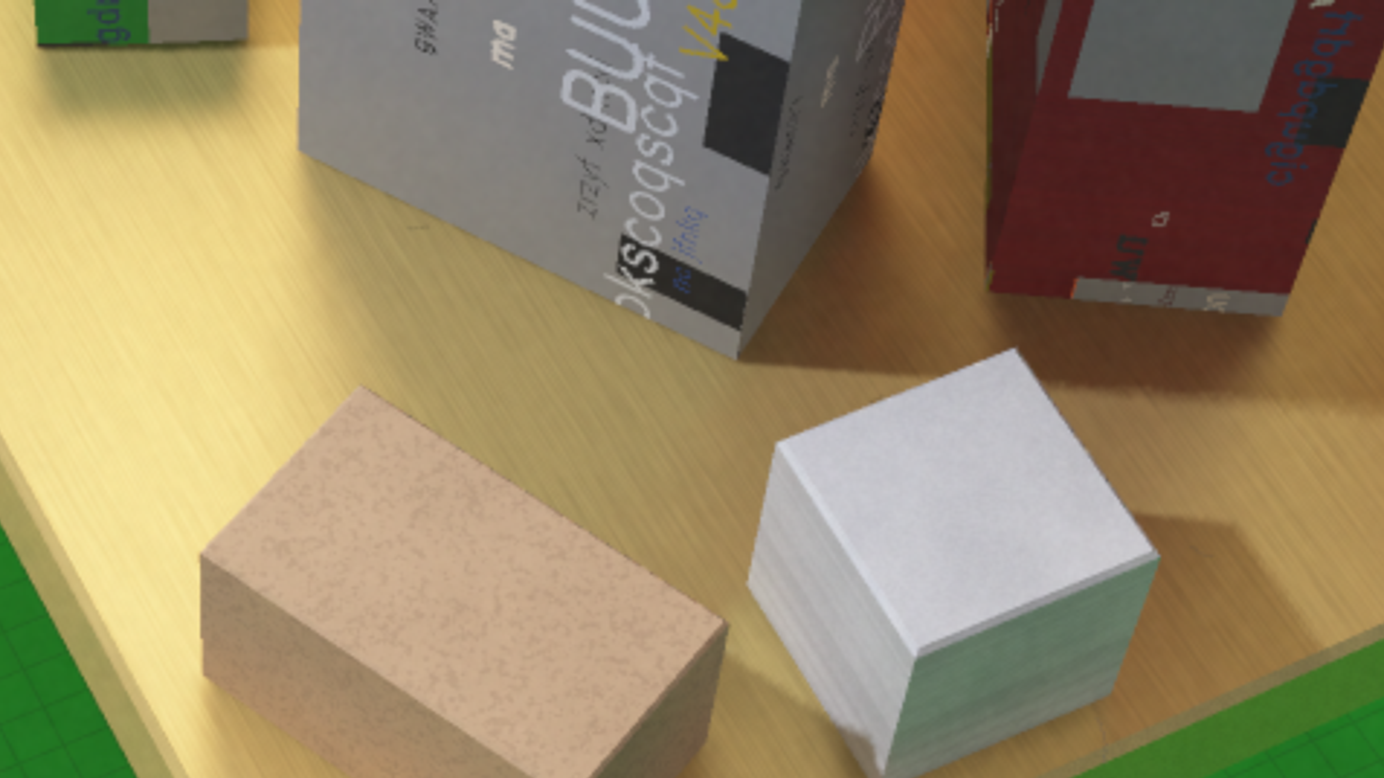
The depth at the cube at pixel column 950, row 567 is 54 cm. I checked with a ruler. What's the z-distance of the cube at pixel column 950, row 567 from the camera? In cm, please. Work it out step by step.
Distance = 54.0 cm, as given
Answer: 54.0 cm
